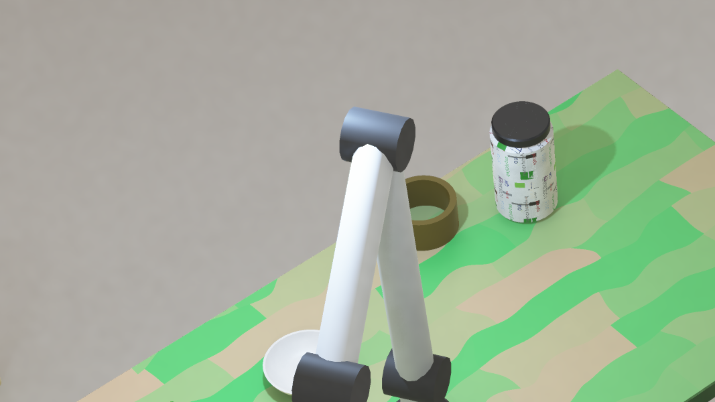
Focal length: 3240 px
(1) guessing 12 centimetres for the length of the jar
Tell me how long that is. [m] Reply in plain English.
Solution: The span of the jar along its longest direction is 0.17 meters.
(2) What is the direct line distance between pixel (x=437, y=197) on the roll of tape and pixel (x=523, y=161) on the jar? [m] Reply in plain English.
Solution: The straight-line distance between pixel (x=437, y=197) on the roll of tape and pixel (x=523, y=161) on the jar is 0.16 meters.
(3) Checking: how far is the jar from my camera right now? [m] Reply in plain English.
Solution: Seen from the camera, the jar lies at a depth of 4.2 meters.
